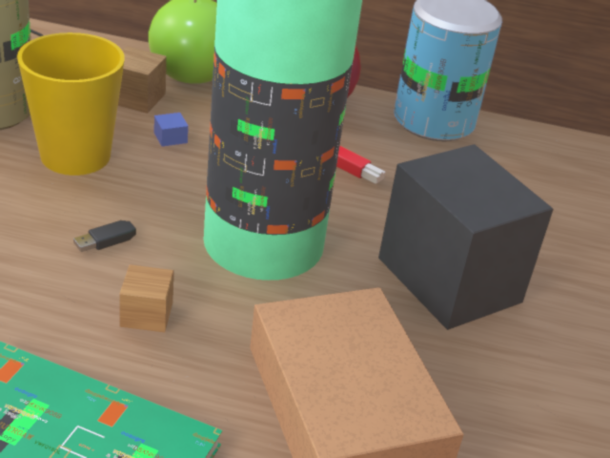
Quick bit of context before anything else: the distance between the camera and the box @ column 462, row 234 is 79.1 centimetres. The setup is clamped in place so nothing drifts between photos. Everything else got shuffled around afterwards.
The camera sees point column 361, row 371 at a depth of 72.3 centimetres.
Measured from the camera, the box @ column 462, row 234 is 79.1 centimetres away.
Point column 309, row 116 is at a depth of 77.4 centimetres.
